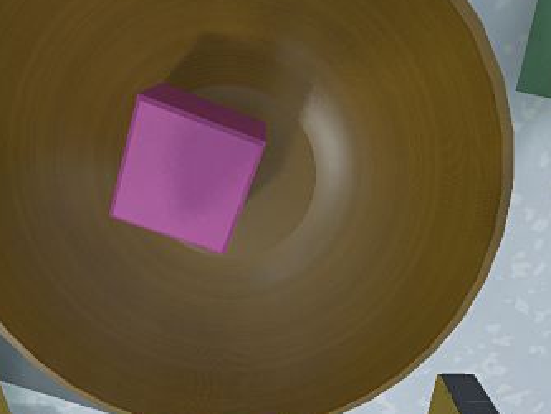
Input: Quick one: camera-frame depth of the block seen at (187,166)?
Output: 15 centimeters
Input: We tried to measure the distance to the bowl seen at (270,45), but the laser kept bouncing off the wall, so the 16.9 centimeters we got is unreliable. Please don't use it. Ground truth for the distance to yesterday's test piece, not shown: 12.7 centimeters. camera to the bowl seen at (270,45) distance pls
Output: 17.6 centimeters
